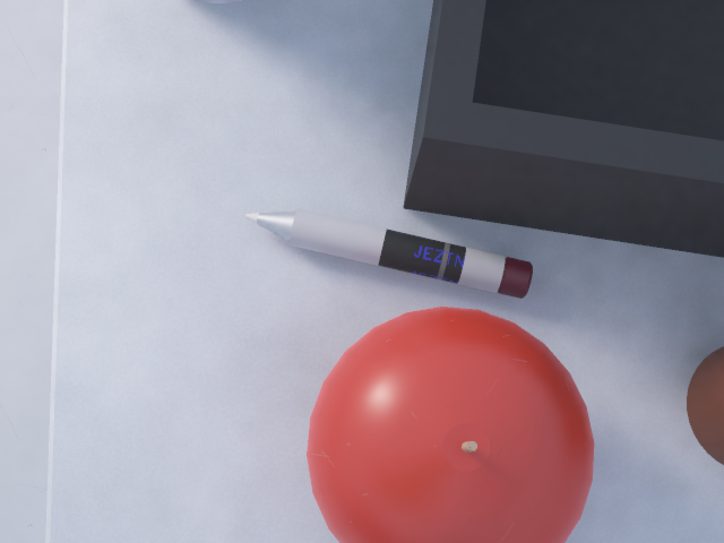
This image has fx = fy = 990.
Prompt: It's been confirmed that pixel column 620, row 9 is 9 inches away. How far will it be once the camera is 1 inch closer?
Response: 8 inches

